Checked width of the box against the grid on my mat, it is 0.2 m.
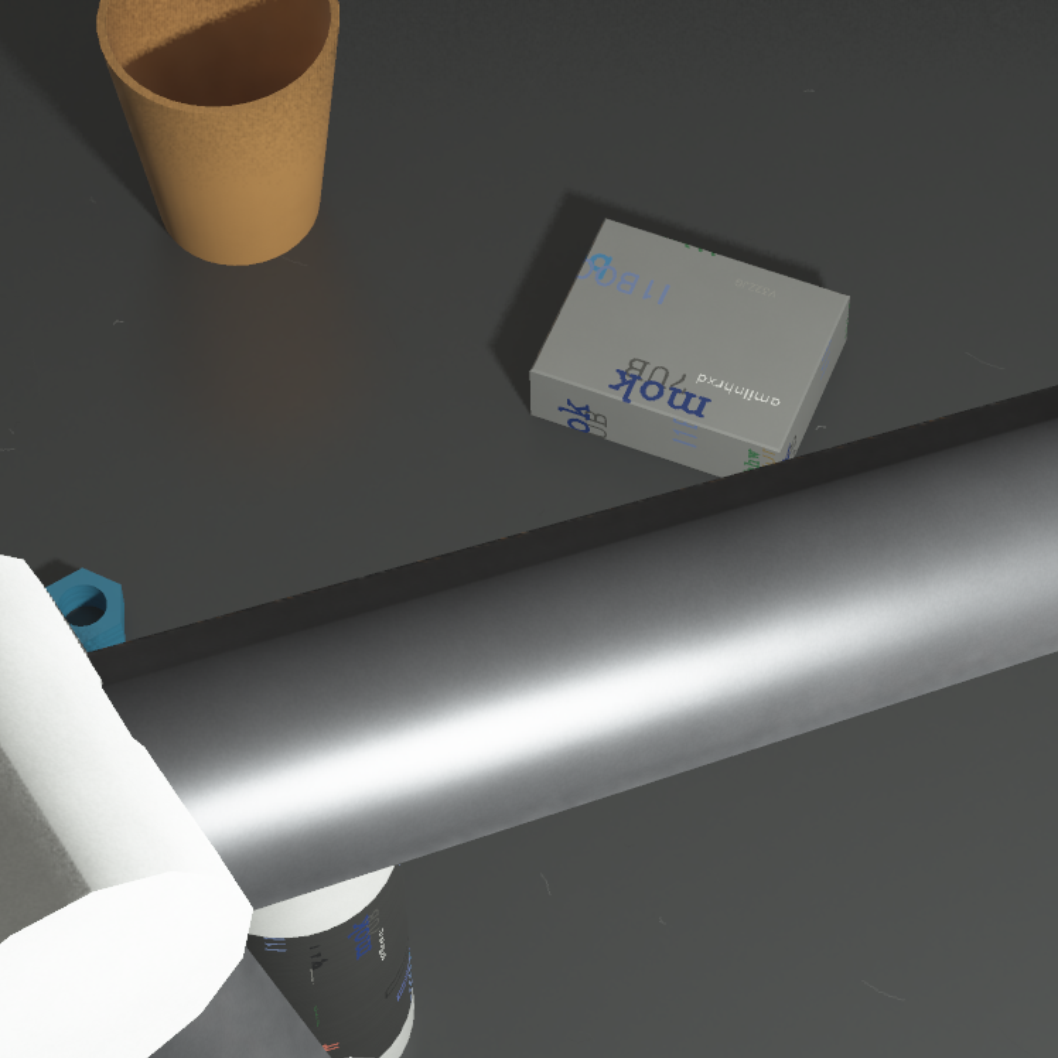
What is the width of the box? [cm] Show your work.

Actual size = 20.0 cm, as given
Answer: 20.0 cm
